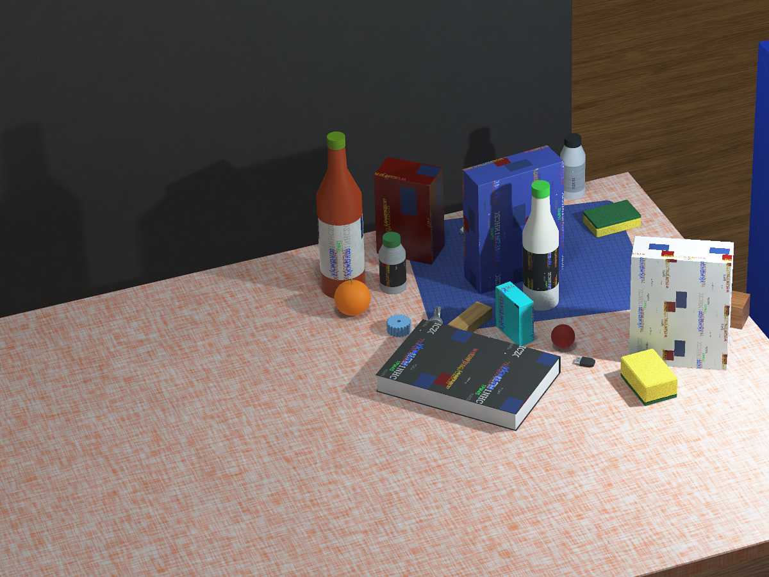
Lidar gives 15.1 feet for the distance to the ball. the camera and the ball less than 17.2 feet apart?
yes
